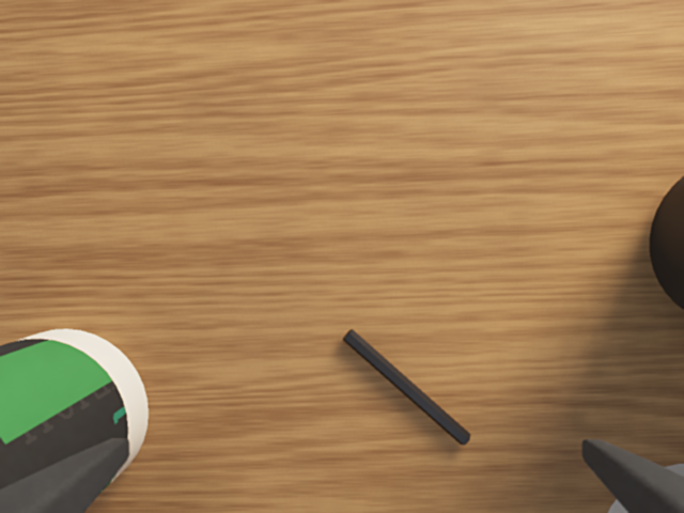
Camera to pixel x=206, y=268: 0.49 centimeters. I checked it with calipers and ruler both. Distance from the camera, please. I think there's been a mix-up: it looks like 17.5 centimeters, not 0.49 centimeters.
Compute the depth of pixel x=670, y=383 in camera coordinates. roughly 16.9 centimeters
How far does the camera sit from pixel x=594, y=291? roughly 16.8 centimeters
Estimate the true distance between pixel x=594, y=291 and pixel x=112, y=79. roughly 19.7 centimeters
